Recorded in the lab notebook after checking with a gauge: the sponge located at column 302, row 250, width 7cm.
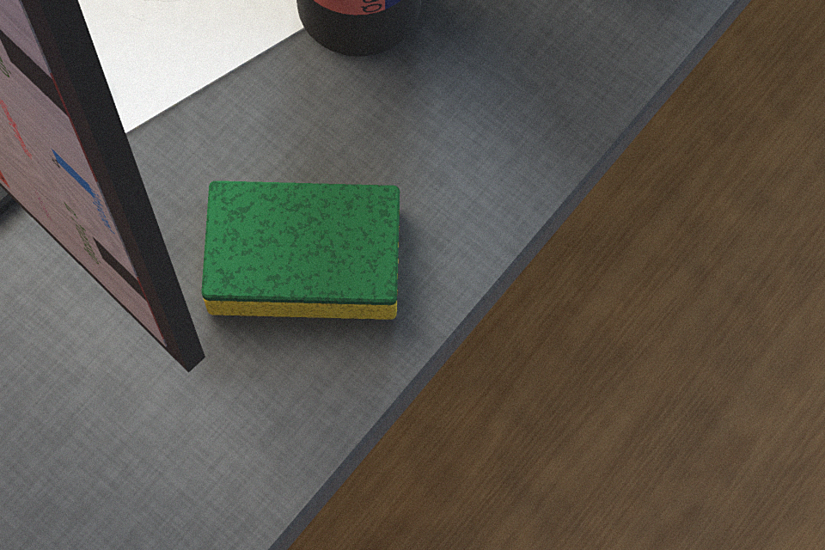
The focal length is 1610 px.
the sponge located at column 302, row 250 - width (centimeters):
7
